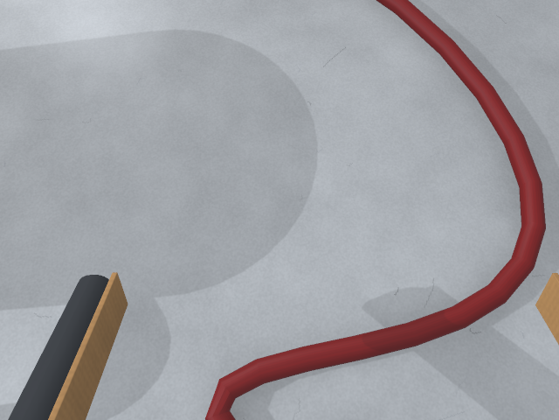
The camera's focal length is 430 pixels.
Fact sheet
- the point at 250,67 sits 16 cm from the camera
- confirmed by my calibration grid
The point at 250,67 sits 16 cm from the camera.
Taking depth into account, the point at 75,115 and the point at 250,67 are 6.4 cm apart.
